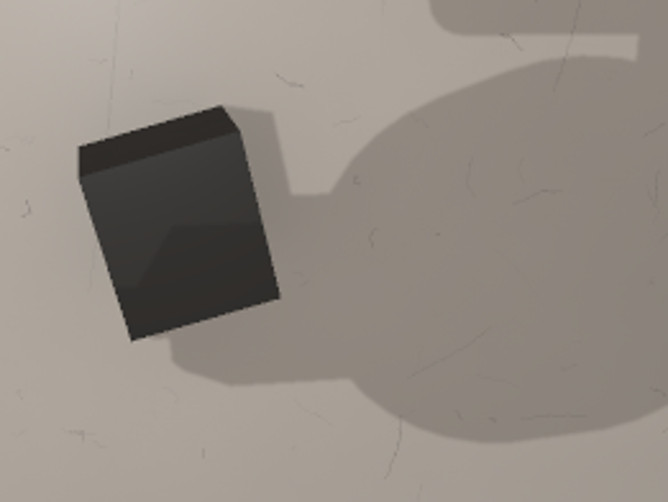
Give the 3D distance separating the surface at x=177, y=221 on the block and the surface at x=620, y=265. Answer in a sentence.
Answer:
The straight-line distance between the surface at x=177, y=221 on the block and the surface at x=620, y=265 is 5.1 in.
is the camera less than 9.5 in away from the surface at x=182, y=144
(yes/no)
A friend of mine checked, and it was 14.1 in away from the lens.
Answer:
No
